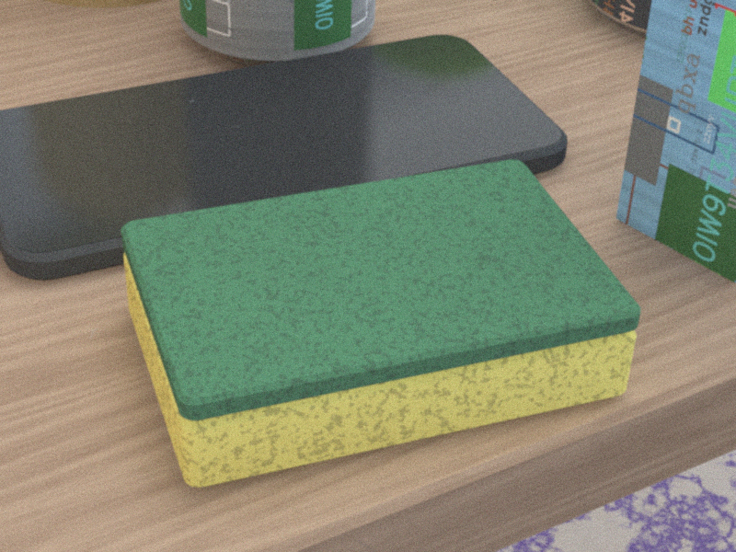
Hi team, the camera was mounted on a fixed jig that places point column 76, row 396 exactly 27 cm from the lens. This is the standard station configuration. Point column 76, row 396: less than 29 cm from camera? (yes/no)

Yes.

